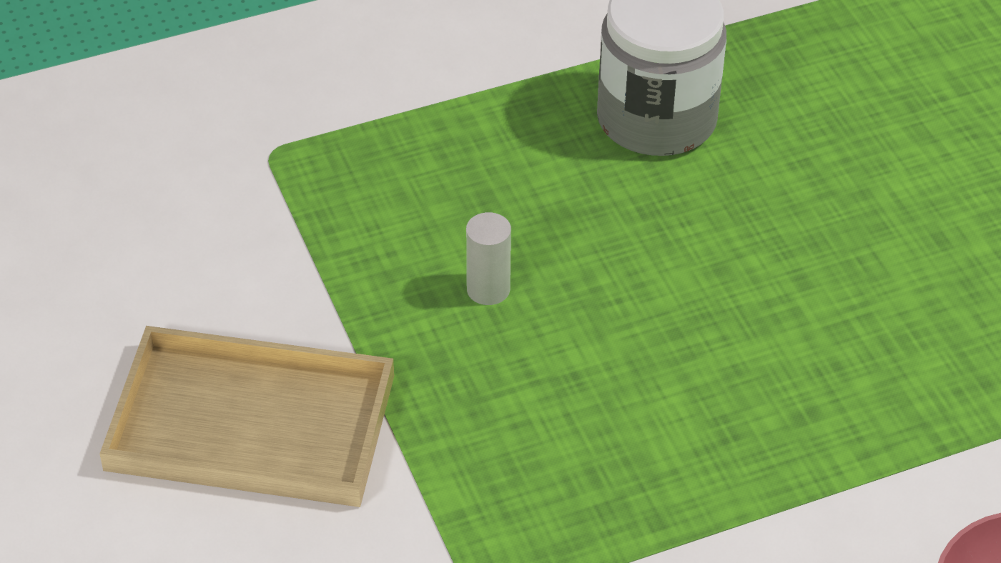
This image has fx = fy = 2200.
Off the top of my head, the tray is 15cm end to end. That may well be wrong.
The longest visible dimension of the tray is 17cm.
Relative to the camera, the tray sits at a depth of 140cm.
